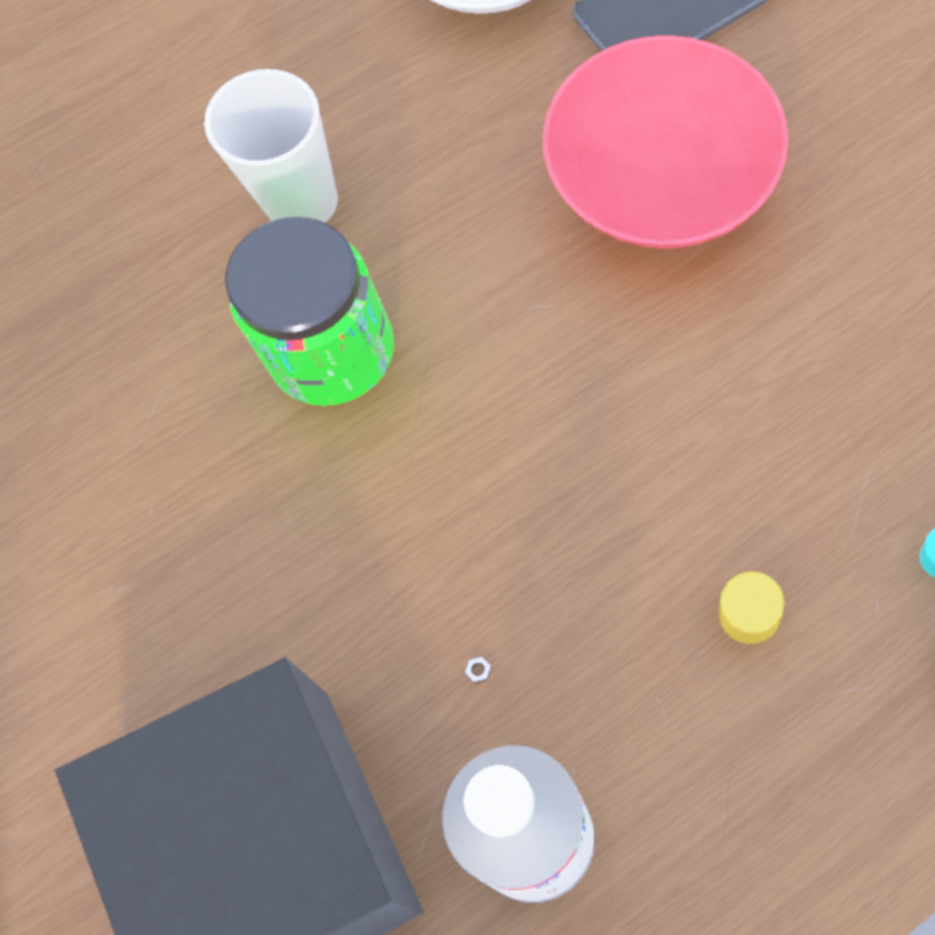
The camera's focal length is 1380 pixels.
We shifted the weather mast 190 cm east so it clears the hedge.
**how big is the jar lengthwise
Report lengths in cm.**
11.8

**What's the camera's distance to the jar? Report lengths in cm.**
78.6

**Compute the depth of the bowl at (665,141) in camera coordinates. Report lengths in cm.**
94.1

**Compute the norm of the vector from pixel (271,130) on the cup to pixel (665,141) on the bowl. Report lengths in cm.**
25.9

